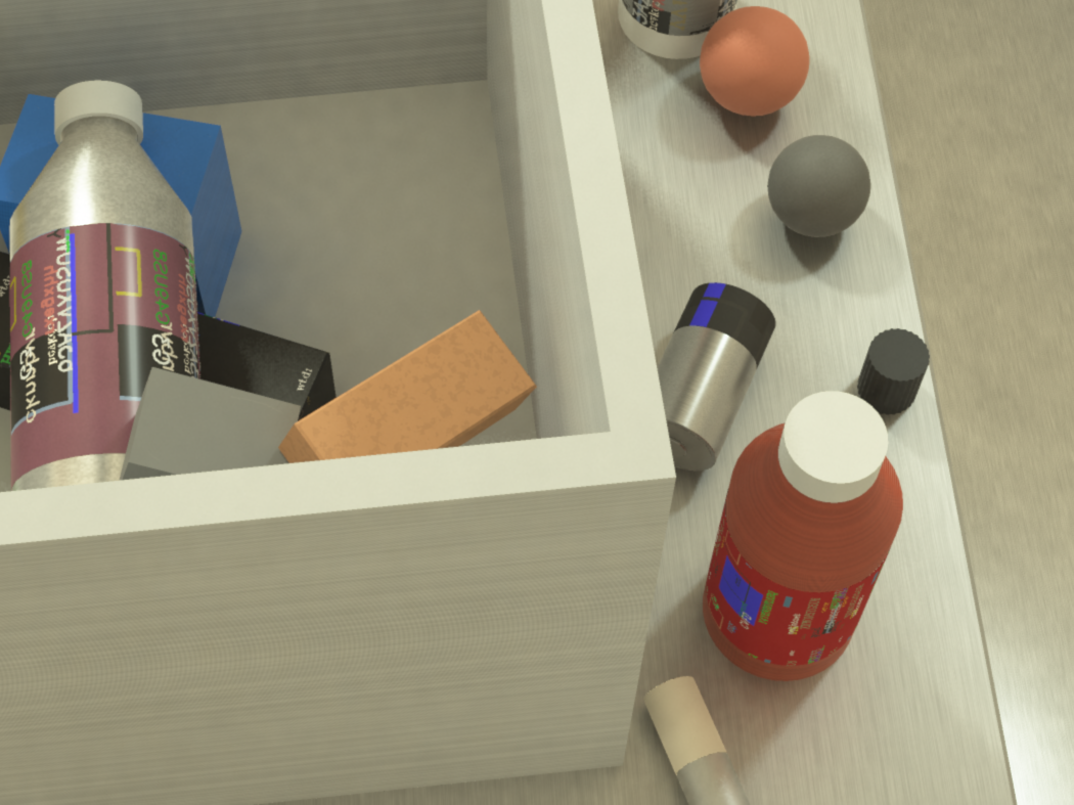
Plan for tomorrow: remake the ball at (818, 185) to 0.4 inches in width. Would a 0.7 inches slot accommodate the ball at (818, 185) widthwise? no
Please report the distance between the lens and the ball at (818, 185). around 28.8 inches
